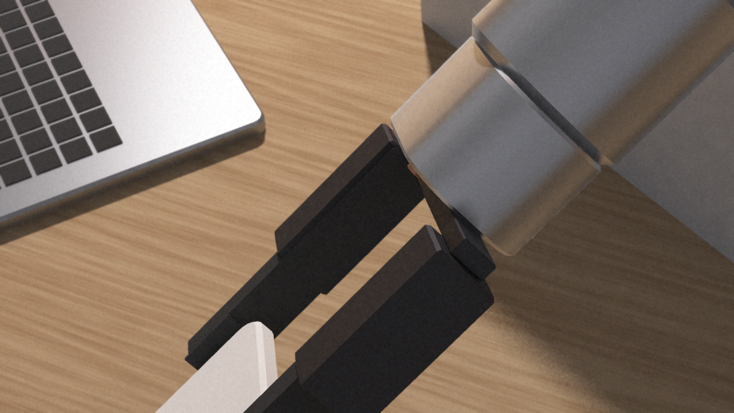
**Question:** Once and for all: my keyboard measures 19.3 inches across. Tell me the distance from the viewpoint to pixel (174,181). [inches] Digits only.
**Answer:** 35.7

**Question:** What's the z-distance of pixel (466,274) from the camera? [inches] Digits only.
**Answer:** 15.9

